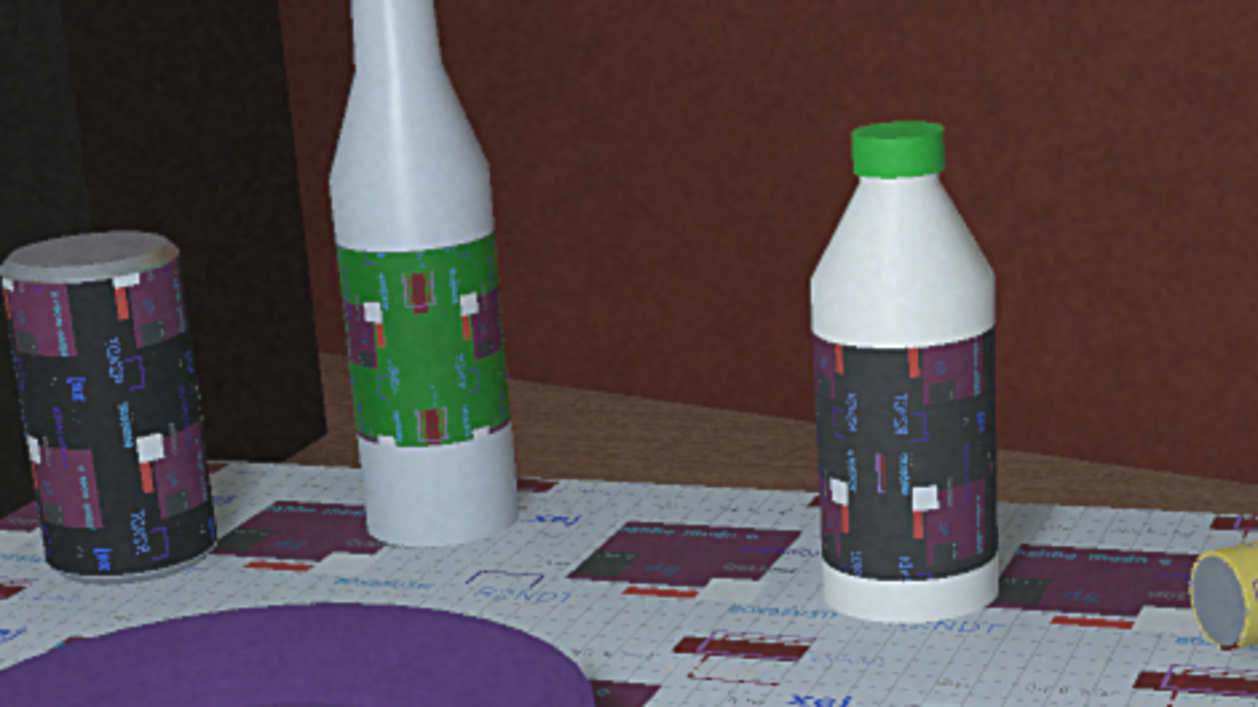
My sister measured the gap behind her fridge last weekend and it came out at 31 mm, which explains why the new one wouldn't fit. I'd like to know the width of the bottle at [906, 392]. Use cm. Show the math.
Distance ≈ 83.6 cm
Edge pixels: (815, 374), (995, 372)
Span in the image = sqrt((995 - 815)^2 + (374 - 372)^2) = 180 px
Focal length ≈ 2500 px
Actual span = distance * span in the image / focal length = 83.6 * 180 / 2500 = 6.0 cm
